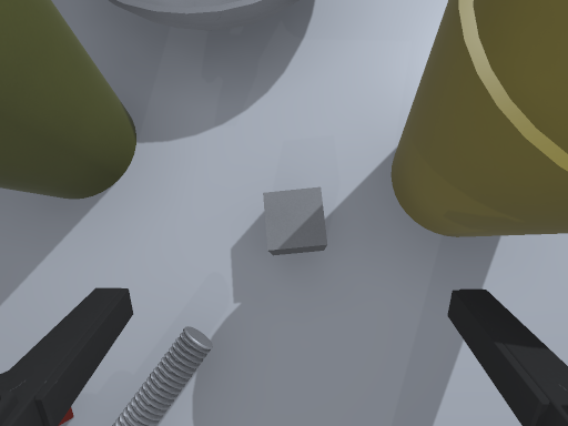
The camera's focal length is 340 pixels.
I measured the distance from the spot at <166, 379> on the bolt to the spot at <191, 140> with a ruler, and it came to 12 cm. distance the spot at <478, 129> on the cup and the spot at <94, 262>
18.1 cm

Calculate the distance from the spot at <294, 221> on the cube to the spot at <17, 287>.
It comes to 15.1 cm.

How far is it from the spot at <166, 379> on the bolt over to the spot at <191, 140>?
I get 12 cm.

